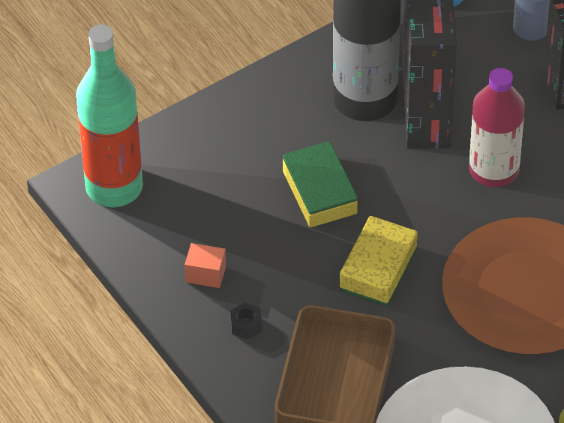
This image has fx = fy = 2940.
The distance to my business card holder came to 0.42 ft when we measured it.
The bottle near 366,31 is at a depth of 13 ft.
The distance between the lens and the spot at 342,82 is 13 ft.
